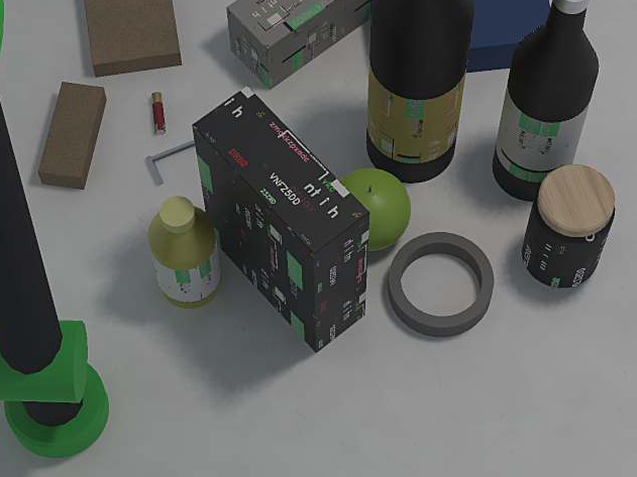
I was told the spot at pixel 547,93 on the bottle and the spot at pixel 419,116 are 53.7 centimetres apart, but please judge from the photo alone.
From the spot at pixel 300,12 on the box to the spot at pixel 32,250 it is 47.1 centimetres.
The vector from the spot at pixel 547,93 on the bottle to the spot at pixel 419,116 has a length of 12.6 centimetres.
